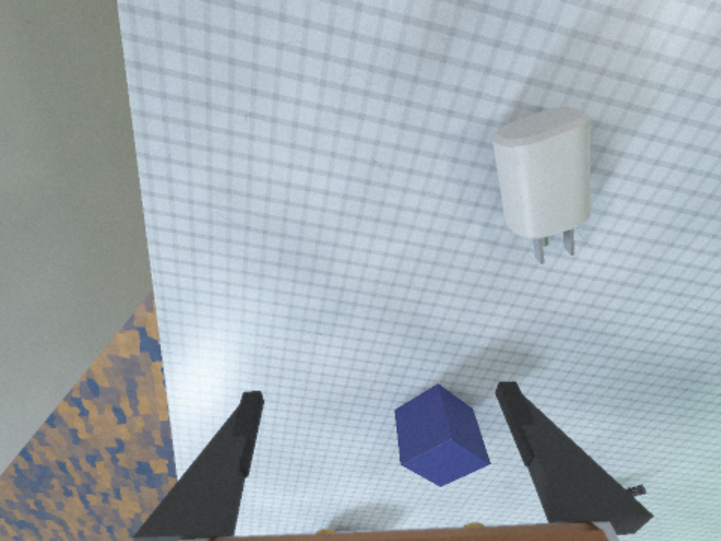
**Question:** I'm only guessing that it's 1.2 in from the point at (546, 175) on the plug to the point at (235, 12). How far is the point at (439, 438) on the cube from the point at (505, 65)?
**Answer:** Around 7.5 in.

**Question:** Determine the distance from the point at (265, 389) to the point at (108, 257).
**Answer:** Around 25.7 in.

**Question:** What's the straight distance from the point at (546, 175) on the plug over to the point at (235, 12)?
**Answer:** Around 4.9 in.

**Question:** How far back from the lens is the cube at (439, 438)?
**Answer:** Around 8.1 in.

